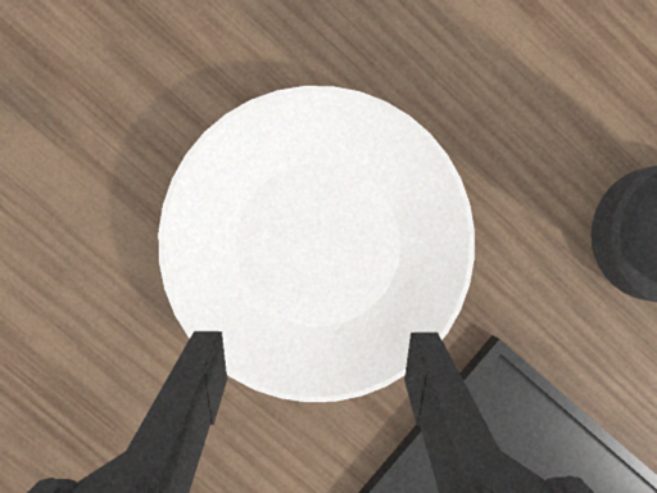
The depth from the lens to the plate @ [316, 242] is 241 mm.
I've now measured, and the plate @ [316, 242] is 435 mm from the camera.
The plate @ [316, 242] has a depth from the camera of 435 mm.
